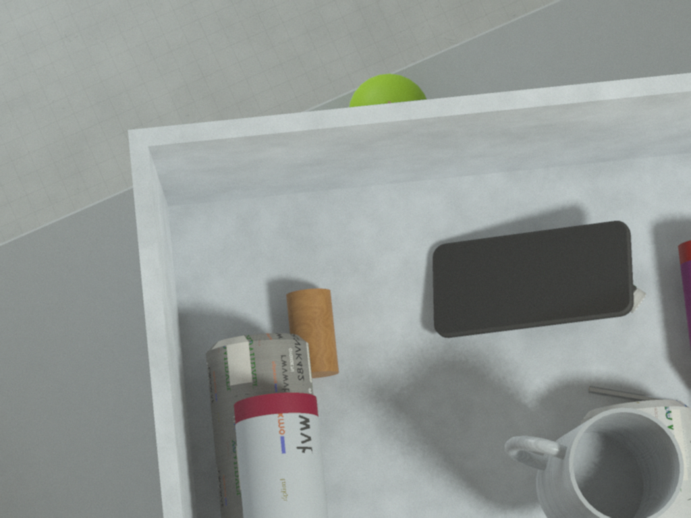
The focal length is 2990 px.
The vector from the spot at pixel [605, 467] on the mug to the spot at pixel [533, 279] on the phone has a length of 0.16 metres.
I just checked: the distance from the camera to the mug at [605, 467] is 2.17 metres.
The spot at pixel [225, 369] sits 2.19 metres from the camera.
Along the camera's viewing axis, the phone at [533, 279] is 2.25 metres out.
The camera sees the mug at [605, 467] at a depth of 2.17 metres.
